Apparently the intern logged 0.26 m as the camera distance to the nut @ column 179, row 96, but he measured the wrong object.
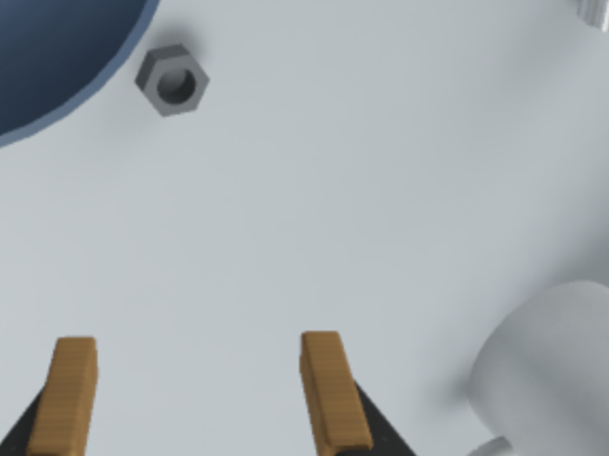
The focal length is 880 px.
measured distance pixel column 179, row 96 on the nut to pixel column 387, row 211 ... 0.088 m
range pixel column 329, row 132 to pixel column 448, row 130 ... 0.042 m
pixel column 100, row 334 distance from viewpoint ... 0.264 m
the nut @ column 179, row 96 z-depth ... 0.23 m
